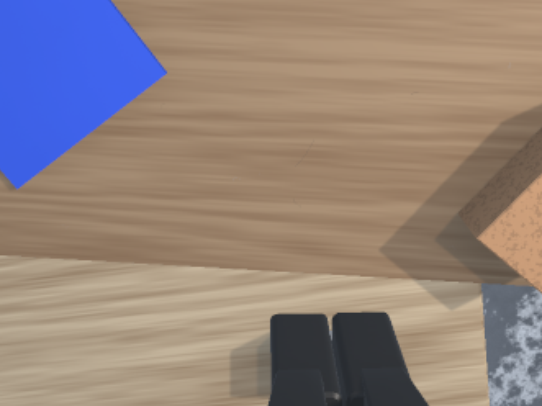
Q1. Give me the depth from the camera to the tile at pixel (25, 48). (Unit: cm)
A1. 33.8cm

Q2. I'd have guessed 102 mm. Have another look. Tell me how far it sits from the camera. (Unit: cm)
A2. 33.8cm

